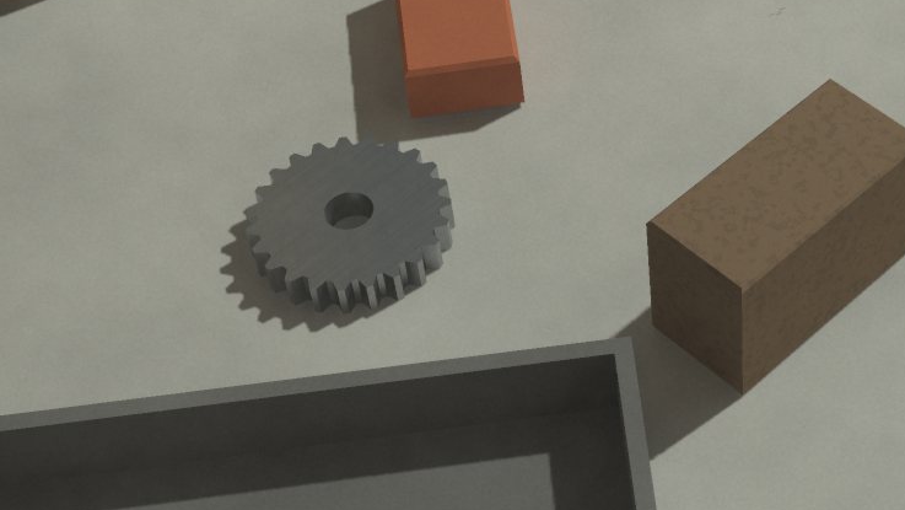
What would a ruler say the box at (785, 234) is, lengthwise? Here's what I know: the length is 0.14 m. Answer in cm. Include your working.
Actual span = 14.0 cm (your figure)
No estimate is needed, so the answer is 14.0 cm.
